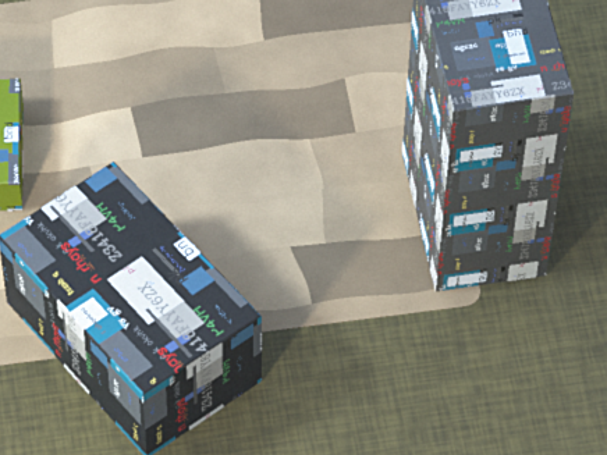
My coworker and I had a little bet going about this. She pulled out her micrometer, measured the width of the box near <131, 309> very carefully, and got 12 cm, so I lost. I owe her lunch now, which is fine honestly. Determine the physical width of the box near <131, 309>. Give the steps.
Actual span ≈ 12.0 cm (as stated)
There's nothing to calculate: the width is 12.0 cm.
